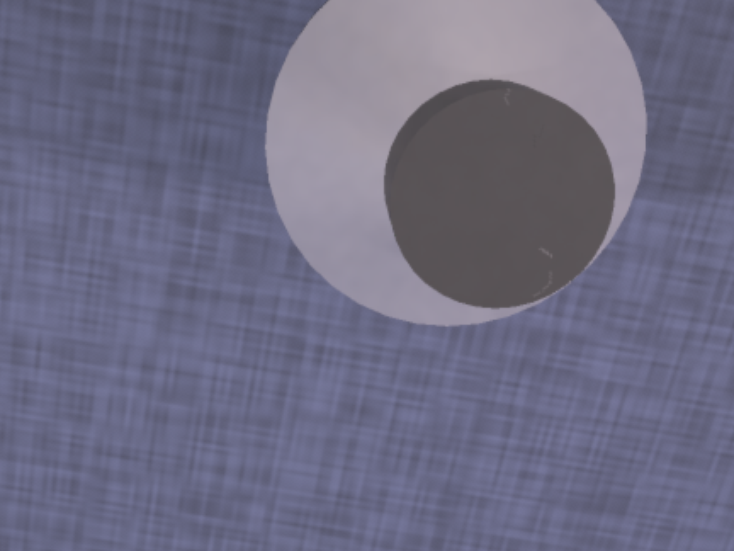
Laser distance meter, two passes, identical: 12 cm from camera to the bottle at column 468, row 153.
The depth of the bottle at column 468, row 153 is 12 cm.
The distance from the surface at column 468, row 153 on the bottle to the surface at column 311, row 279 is 16.7 cm.
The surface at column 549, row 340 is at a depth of 29.4 cm.
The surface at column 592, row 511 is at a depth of 31.5 cm.
